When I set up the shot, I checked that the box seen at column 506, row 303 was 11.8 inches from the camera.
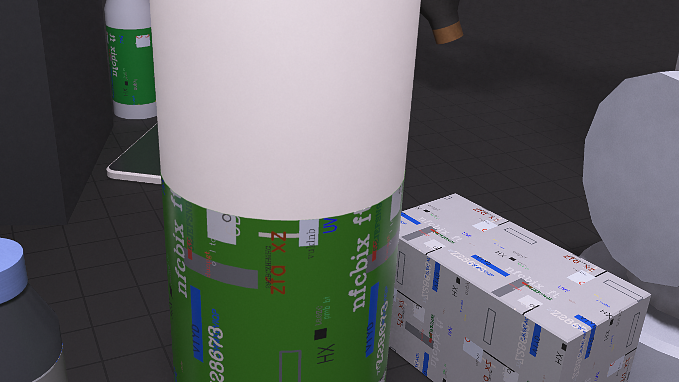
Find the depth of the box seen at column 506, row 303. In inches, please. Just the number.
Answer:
11.8
